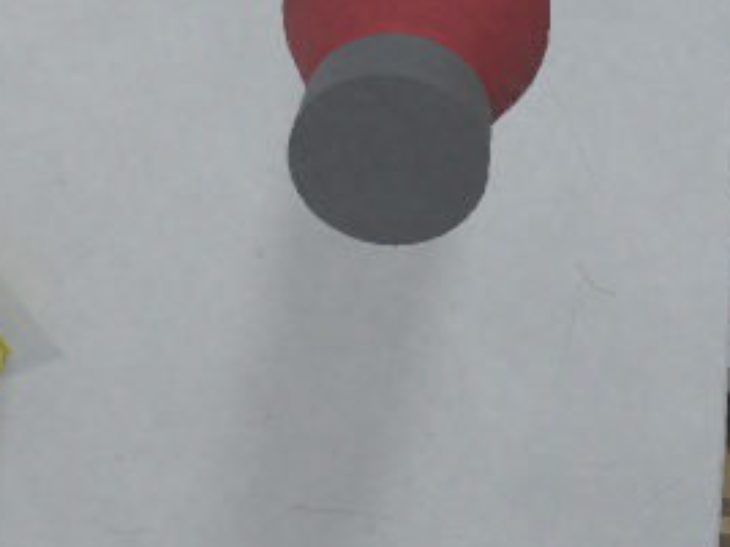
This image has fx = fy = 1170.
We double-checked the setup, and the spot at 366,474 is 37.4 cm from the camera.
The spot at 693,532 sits 37.3 cm from the camera.
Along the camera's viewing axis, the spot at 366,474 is 37.4 cm out.
